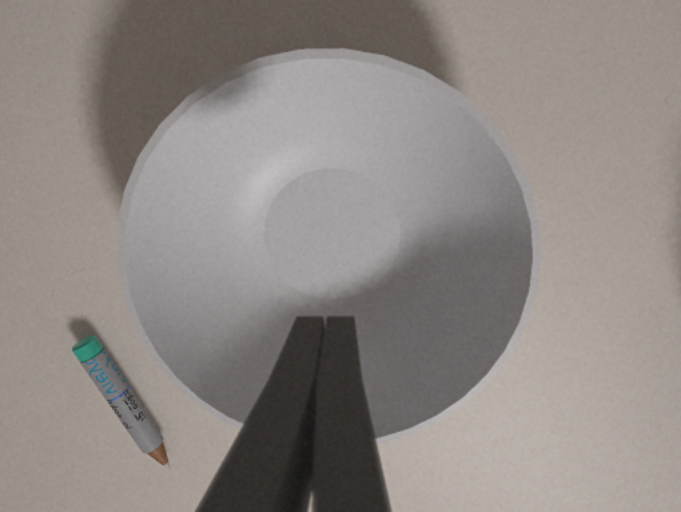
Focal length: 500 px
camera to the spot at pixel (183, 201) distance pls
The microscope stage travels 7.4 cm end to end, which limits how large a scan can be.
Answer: about 20.5 cm
